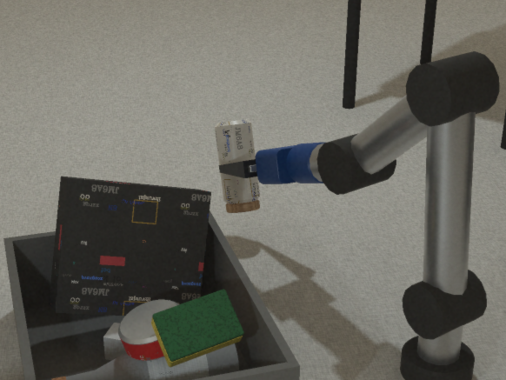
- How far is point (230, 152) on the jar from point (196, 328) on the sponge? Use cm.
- 44.3 centimeters.
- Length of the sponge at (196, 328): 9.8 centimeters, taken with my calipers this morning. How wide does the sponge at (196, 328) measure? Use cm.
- 6.6 centimeters.
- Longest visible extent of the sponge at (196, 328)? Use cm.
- 9.8 centimeters.
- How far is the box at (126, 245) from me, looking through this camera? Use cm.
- 125.5 centimeters.
